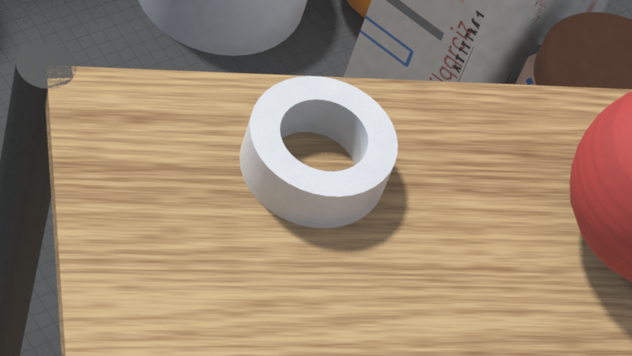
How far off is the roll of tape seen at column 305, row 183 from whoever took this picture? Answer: 68cm.
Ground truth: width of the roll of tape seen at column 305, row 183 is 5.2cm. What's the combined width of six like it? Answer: 31.2cm.
